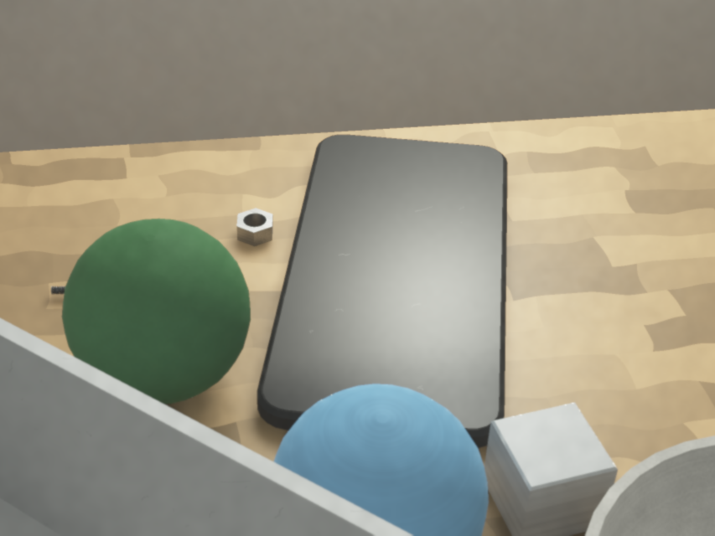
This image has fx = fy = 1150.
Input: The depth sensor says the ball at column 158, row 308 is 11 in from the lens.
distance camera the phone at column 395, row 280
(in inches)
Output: 14 in
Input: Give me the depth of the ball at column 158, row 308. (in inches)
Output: 11 in
